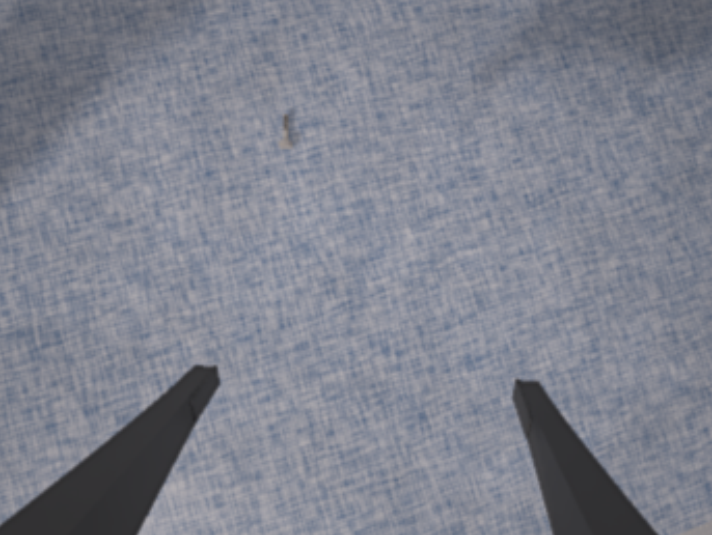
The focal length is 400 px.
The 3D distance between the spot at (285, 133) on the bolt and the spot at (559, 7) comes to 25 centimeters.
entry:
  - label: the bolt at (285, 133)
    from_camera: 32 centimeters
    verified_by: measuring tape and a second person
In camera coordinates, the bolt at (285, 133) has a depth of 32 centimeters.
